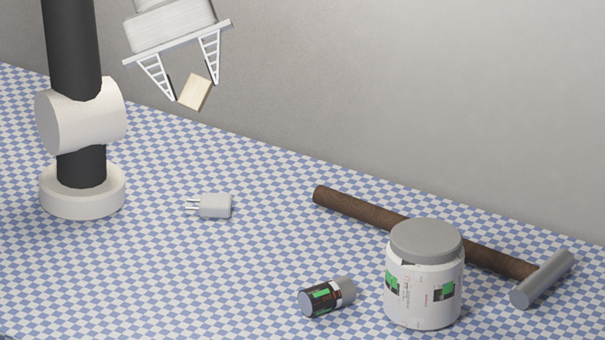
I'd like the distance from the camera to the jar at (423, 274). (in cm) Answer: 255 centimetres.
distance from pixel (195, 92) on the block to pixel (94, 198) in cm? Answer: 39 centimetres.
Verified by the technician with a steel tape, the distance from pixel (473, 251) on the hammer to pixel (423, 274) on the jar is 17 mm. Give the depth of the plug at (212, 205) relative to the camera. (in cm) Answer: 279 centimetres.
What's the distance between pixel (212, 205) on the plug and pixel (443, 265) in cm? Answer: 36 centimetres.
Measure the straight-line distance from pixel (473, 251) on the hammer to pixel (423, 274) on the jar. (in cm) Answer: About 17 centimetres, going by the photo. Is 17 mm a typo?
